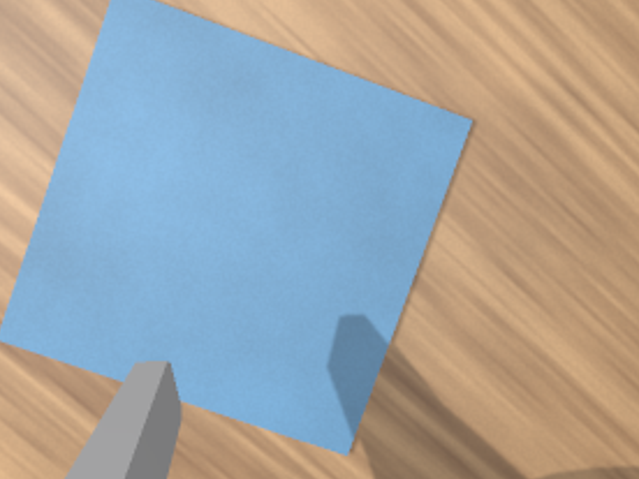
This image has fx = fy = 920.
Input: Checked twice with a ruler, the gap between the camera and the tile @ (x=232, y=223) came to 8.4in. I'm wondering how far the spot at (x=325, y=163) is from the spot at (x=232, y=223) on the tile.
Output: 1in
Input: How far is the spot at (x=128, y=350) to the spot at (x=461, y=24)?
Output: 4.2in
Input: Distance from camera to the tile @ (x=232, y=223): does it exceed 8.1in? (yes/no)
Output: yes
